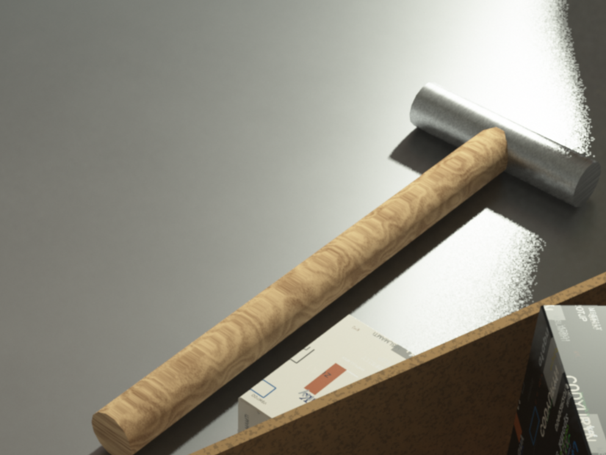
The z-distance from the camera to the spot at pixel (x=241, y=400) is 0.71 metres.
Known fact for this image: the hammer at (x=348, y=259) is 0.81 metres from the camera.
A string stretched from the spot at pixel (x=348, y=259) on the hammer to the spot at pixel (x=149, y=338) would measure 0.106 metres.
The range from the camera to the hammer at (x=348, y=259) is 0.81 metres.
